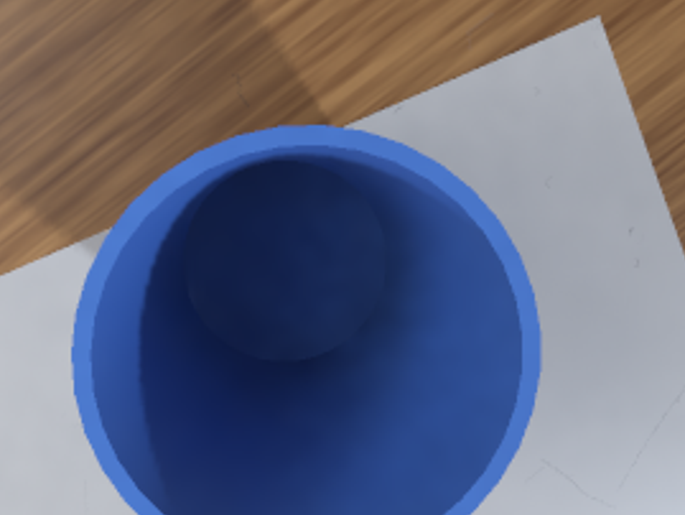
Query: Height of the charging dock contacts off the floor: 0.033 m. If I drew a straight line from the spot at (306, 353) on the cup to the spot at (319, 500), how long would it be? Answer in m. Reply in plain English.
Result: Measured in 3D, the distance from the spot at (306, 353) on the cup to the spot at (319, 500) is 0.07 m.
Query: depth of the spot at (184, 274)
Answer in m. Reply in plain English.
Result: Seen from the camera, the spot at (184, 274) lies at a depth of 0.294 m.
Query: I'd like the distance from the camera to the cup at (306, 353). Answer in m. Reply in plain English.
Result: Seen from the camera, the cup at (306, 353) lies at a depth of 0.3 m.
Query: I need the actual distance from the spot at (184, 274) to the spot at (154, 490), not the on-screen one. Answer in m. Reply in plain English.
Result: In the real scene, the spot at (184, 274) and the spot at (154, 490) are separated by 0.09 m, point to point.
